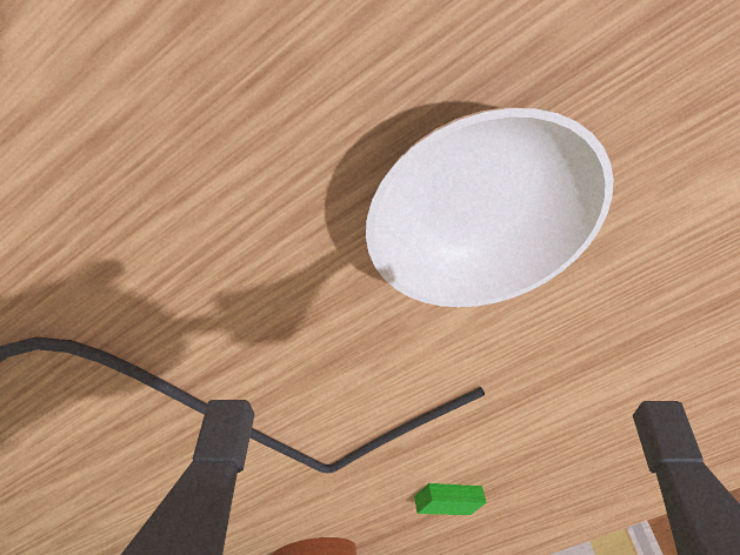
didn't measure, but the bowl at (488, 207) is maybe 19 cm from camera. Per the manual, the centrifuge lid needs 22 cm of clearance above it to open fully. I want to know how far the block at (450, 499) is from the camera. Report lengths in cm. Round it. 41
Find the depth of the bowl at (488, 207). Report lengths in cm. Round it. 21
